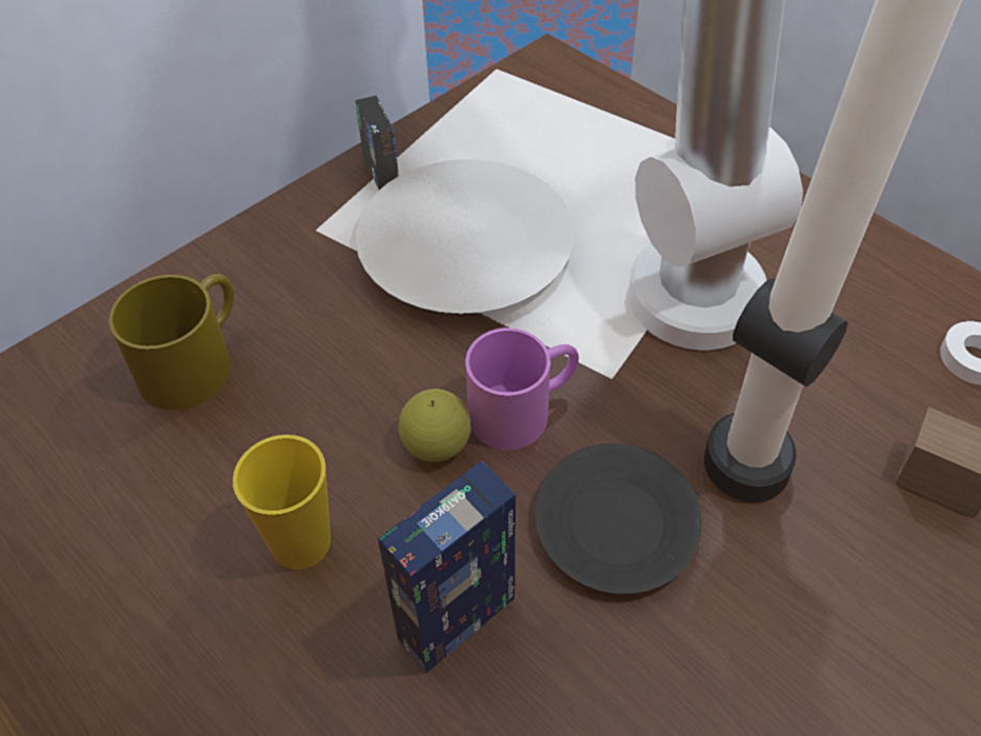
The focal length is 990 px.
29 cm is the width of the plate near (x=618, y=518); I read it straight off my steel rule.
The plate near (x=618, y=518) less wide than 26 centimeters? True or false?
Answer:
False.
